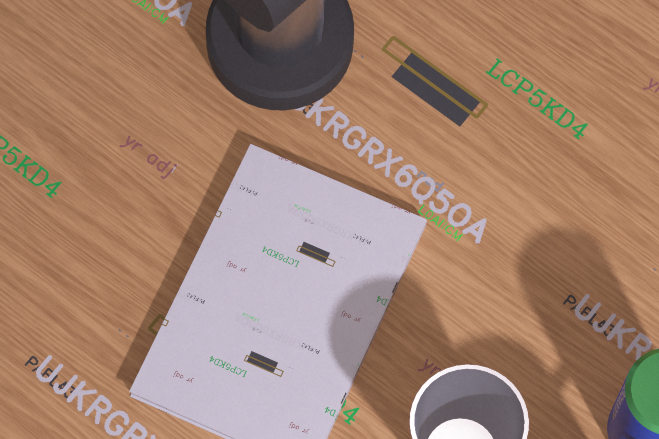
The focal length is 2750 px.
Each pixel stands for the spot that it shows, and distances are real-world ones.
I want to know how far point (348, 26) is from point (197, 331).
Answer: about 0.9 feet
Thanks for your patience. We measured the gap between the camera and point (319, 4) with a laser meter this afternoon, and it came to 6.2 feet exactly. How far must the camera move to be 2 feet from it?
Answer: 4.2 feet
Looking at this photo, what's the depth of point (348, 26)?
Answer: about 6.4 feet
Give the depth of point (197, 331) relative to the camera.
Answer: about 6.3 feet
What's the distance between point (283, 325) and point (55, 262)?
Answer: about 0.6 feet
